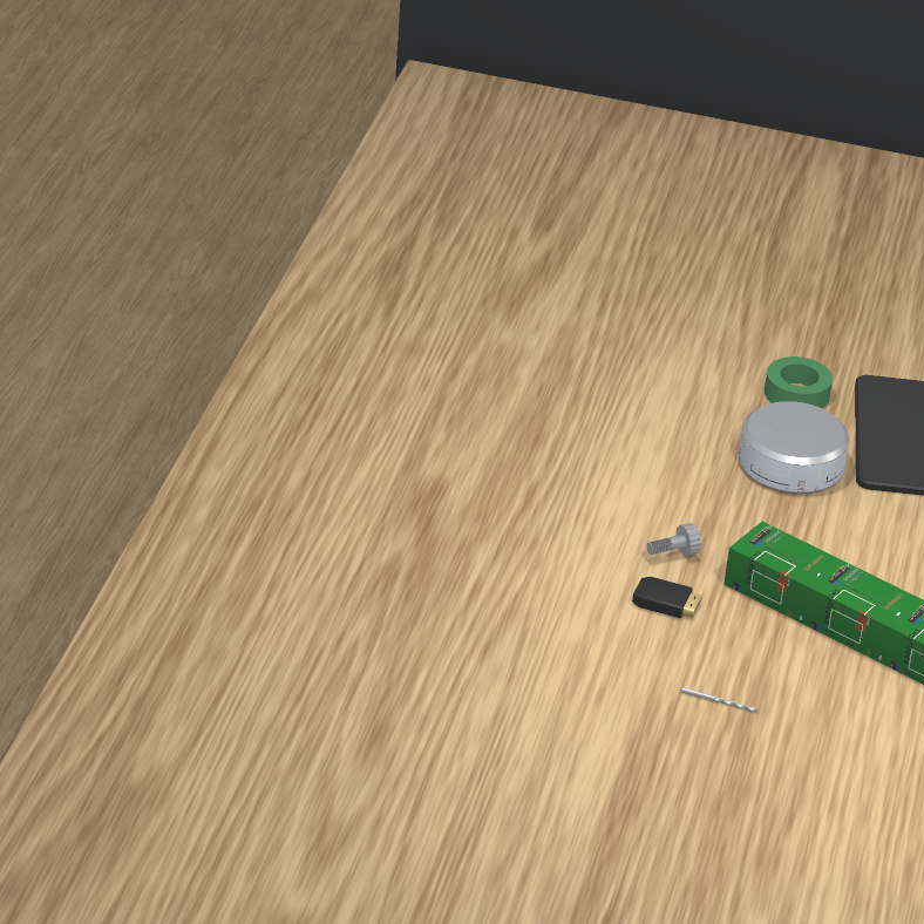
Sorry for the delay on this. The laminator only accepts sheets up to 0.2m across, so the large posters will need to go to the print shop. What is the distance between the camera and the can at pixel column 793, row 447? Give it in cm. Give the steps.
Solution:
Actual size ≈ 8.3 cm
Edge pixels: (740, 440), (846, 455)
Apparent size = √((846 - 740)² + (455 - 440)²) = 107 px
Focal length ≈ 3270 px
Depth = focal length · actual size / apparent size = 3270 · 8.3 / 107 = 253.7 cm
